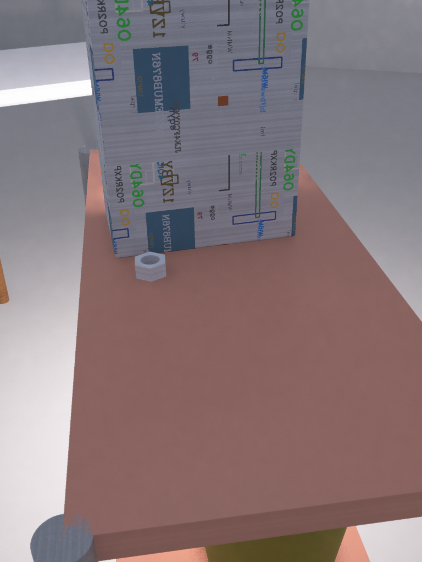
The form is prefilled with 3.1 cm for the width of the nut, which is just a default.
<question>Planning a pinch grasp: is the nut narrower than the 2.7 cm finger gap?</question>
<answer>yep</answer>
